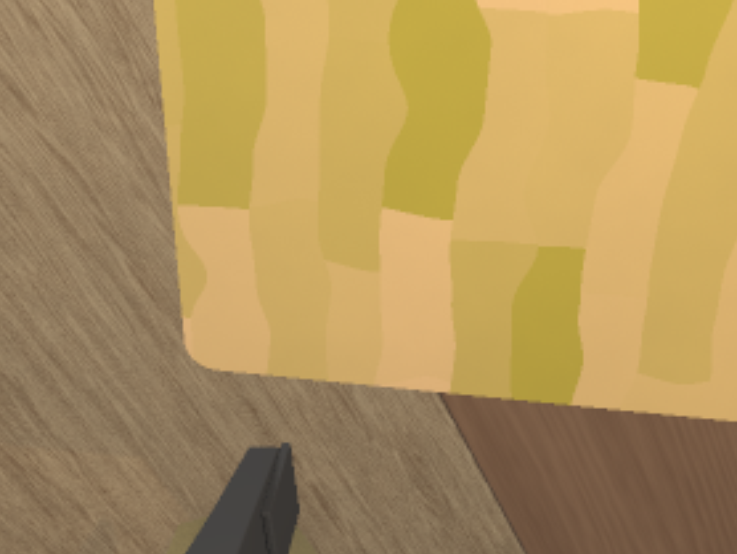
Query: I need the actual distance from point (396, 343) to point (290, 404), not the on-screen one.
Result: around 115.3 cm
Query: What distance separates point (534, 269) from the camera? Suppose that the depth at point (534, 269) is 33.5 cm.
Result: 33.5 cm
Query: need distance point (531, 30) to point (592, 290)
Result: around 10 cm
